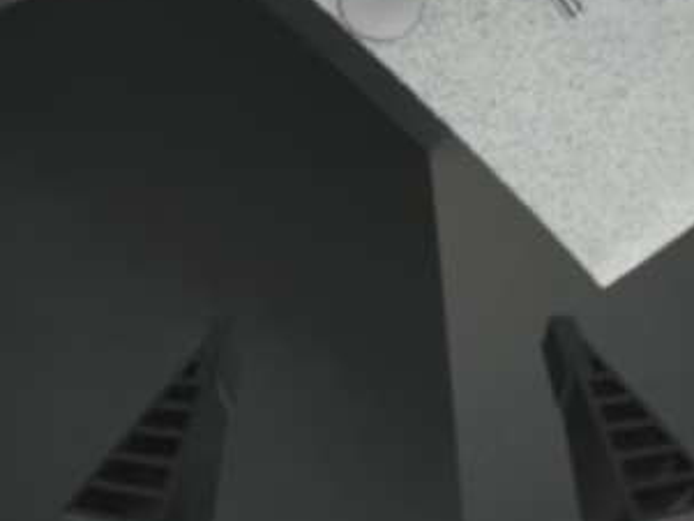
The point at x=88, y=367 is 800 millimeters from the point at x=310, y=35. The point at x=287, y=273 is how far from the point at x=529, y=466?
1794 millimeters.
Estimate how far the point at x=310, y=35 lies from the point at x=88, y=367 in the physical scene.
800 millimeters.
